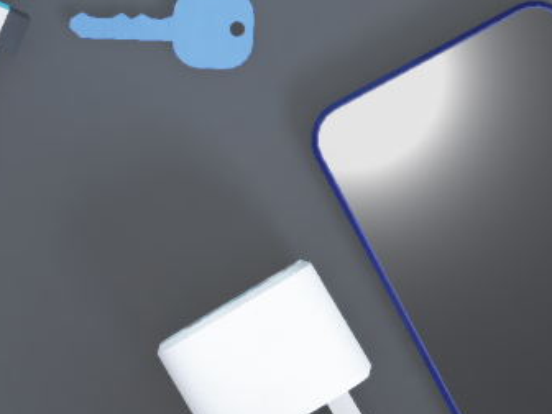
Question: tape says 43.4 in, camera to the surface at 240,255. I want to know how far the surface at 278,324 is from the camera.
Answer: Approx. 41.8 in.

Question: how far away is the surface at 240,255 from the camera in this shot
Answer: 43.4 in.

